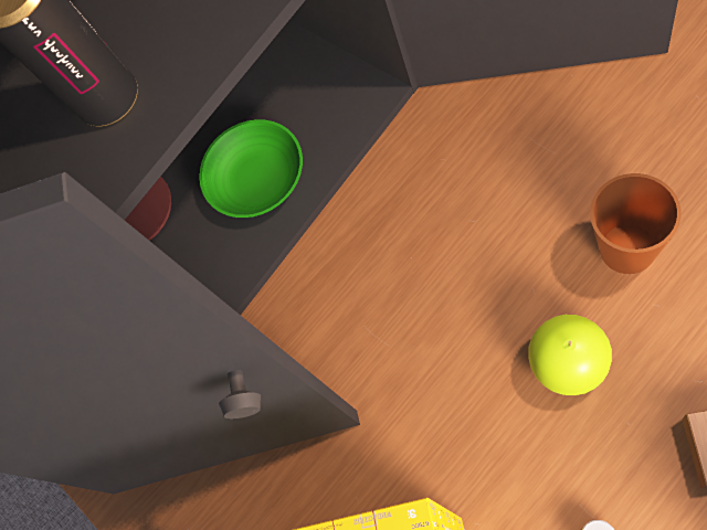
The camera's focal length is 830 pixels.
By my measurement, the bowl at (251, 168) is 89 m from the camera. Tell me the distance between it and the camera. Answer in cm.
That 89 m doesn't fit this picture. I'd estimate 88.7 cm.
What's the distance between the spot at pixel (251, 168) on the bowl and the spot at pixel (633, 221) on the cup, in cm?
That's roughly 39.2 cm.
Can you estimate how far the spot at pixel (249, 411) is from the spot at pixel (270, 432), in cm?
Straight line: 19 cm.
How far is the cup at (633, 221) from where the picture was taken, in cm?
Its depth is about 77.7 cm.
